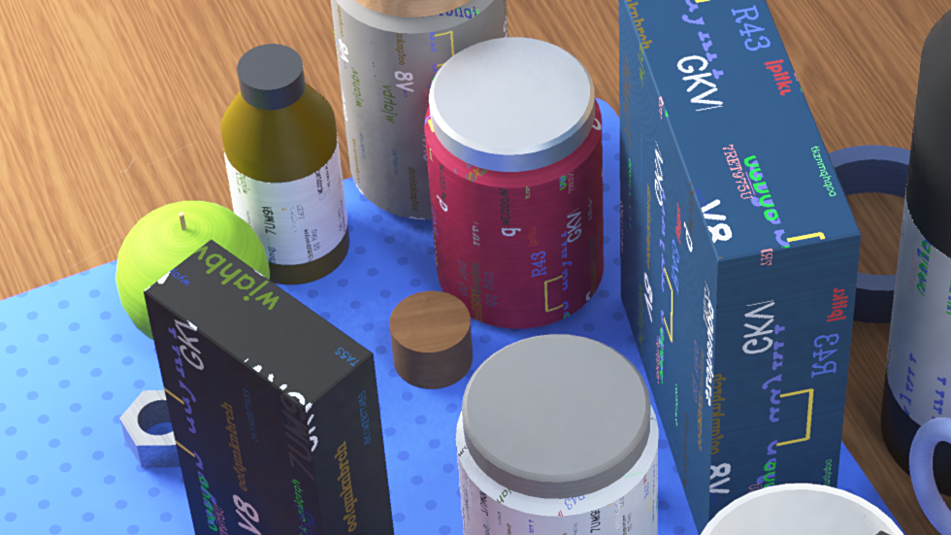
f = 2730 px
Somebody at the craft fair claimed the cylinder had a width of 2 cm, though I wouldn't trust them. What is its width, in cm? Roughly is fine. 4
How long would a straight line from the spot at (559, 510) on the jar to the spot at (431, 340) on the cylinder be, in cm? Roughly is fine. 22
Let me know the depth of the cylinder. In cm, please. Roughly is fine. 127
